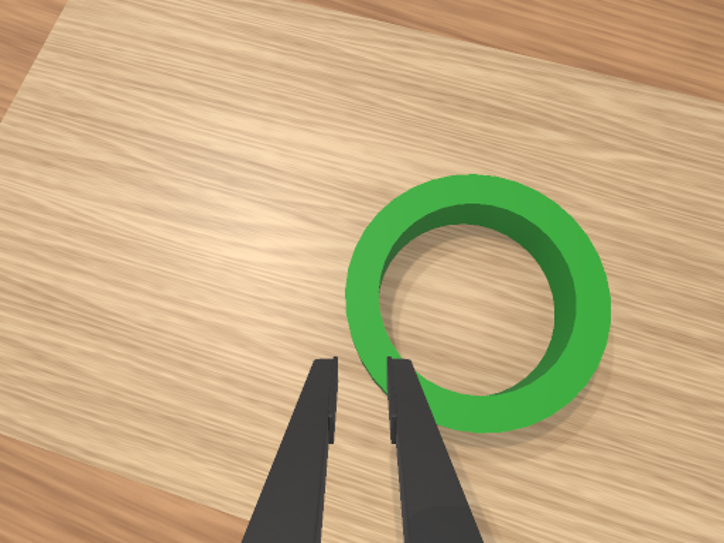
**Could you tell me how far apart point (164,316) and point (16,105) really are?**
Around 13.6 cm.

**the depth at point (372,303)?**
Around 19.3 cm.

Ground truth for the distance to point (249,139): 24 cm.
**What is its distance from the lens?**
24 cm.

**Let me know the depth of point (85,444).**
Around 20.5 cm.

